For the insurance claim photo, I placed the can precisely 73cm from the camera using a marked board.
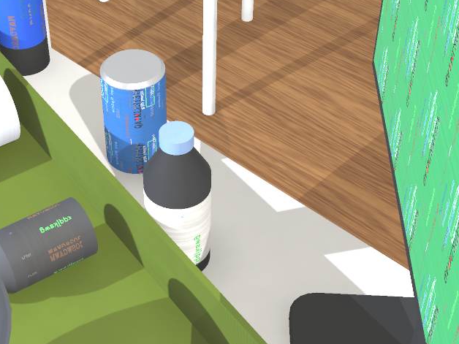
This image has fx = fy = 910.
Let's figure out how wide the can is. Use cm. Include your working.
Depth ≈ 73.0 cm (as stated)
Endpoints: (103, 114), (165, 109)
Span in the image = √((165 - 103)² + (114 - 109)²) = 62 px
Physical span = depth × span in the image / focal length = 73.0 × 62 / 910 = 5.0 cm
